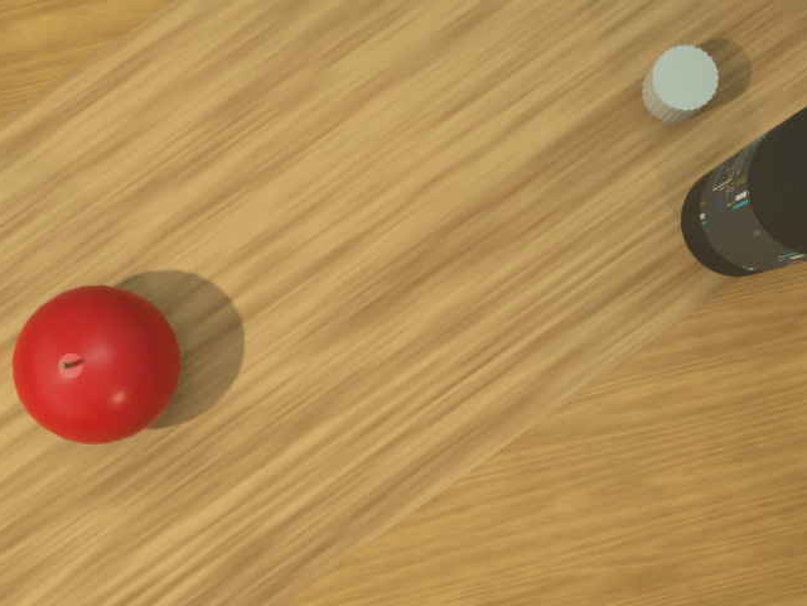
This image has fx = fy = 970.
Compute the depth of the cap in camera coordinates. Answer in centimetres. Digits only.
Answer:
49.5
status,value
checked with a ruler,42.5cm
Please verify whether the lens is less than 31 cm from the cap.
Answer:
nope
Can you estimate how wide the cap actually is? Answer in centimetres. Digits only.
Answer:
3.3
